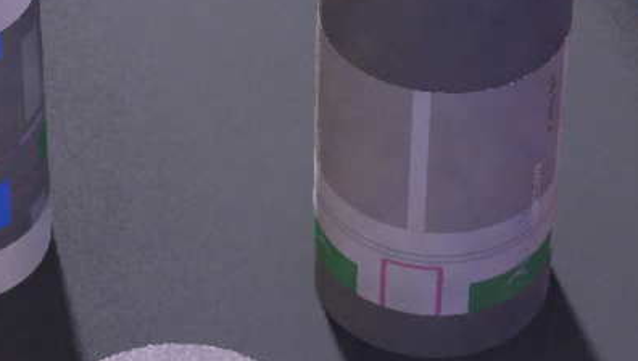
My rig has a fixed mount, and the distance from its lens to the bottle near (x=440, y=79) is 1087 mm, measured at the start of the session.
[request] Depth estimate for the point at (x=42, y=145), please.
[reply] 1175 mm.
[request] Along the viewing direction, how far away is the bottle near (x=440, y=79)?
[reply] 1087 mm.
